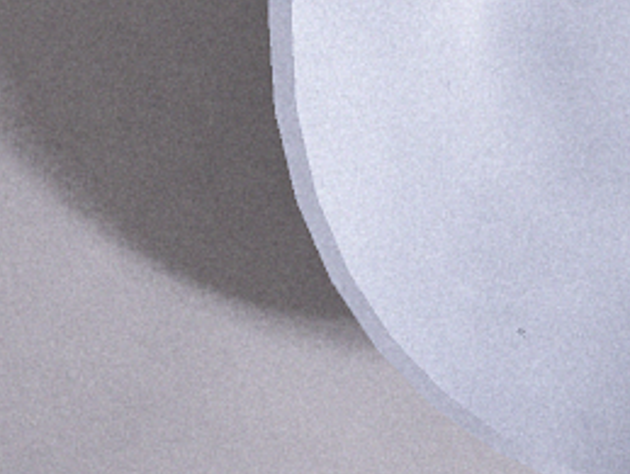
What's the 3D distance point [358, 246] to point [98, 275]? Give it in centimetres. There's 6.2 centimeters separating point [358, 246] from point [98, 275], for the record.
6.2 centimeters
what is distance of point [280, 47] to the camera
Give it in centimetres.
11.6 centimeters
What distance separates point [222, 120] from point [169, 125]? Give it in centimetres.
1 centimeter
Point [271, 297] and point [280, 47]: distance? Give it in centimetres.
6.3 centimeters
